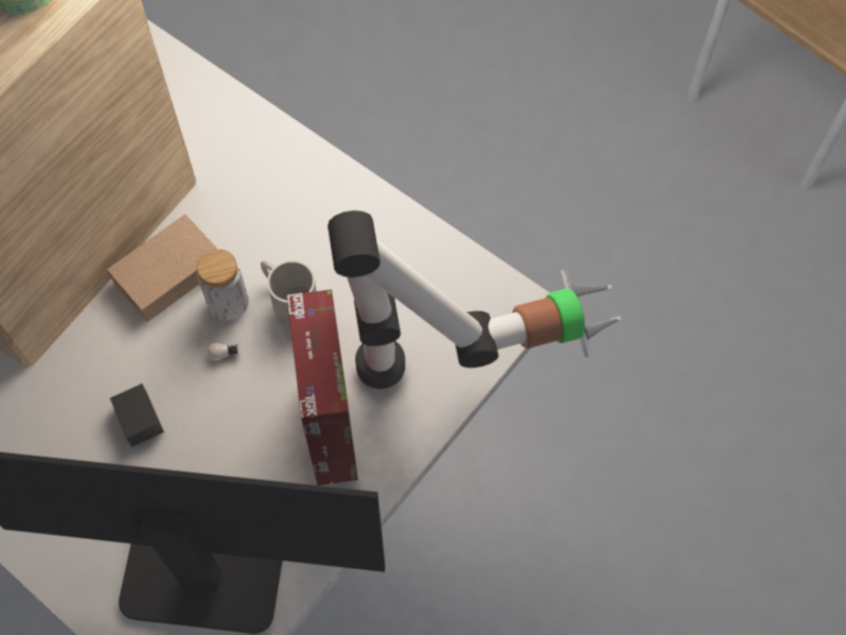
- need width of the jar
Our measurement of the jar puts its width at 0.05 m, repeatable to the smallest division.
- 0.05 m
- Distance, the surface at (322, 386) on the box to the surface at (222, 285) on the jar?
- 0.26 m
